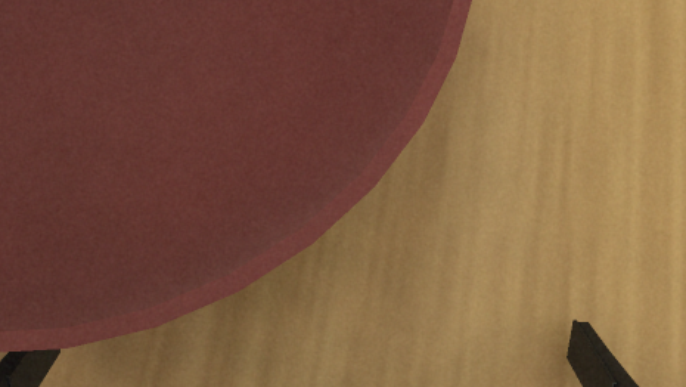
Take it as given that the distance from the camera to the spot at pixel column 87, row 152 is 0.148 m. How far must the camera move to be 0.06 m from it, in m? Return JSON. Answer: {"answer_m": 0.088}
